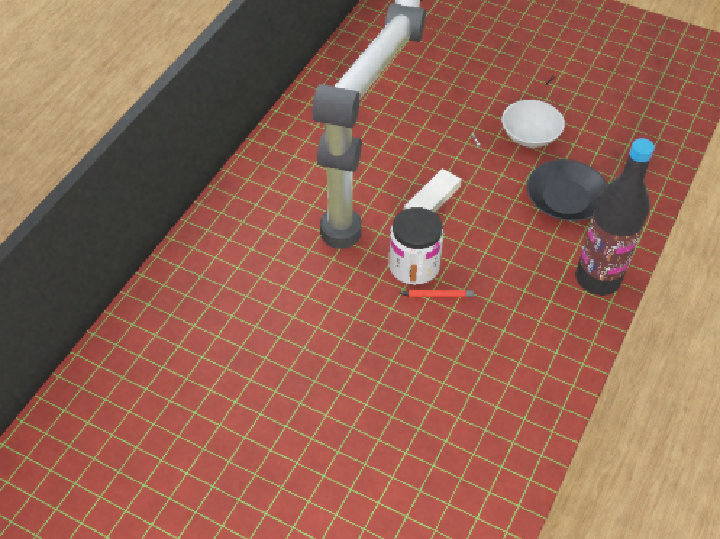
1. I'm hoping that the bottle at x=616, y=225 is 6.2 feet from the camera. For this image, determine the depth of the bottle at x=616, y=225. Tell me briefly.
4.7 feet.
